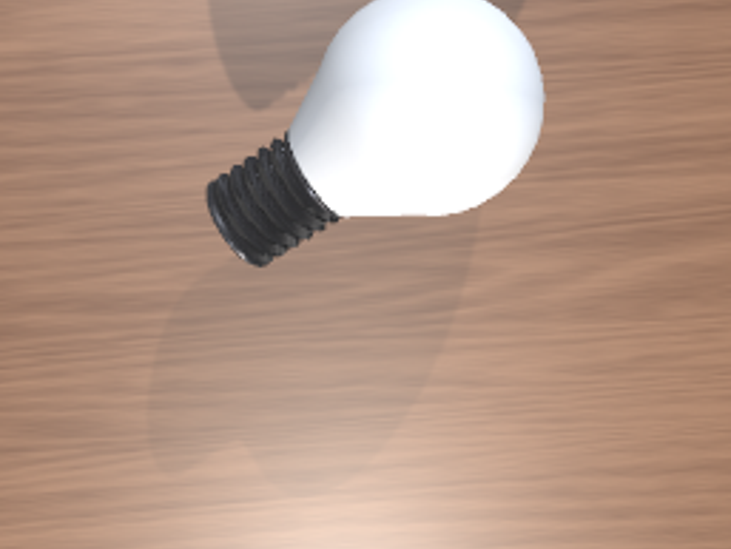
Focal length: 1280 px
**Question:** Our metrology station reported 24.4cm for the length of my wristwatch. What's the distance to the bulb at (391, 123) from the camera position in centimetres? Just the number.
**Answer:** 18.4

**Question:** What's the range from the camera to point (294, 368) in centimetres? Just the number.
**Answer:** 24.7

